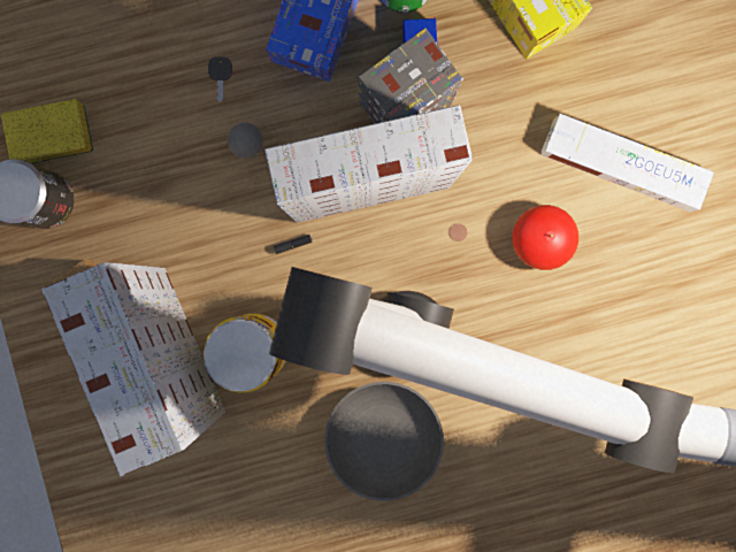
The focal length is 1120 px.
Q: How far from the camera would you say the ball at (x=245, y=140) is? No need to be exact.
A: 123 cm
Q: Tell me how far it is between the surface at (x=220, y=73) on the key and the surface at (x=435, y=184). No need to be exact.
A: 29 cm
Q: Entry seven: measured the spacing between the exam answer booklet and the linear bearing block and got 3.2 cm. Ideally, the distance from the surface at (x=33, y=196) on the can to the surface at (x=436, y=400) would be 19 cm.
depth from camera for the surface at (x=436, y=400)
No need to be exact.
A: 127 cm
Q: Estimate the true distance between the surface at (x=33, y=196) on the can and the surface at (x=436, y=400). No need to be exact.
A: 49 cm
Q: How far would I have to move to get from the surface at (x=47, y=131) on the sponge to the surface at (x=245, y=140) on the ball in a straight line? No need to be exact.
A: 22 cm
